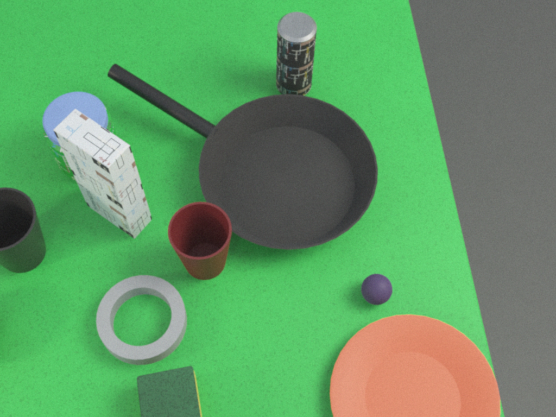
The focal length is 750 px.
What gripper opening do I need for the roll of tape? About 10.8 centimeters.
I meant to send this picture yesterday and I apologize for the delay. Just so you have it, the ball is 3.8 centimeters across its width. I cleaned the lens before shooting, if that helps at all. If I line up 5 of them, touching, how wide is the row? 19 centimeters.
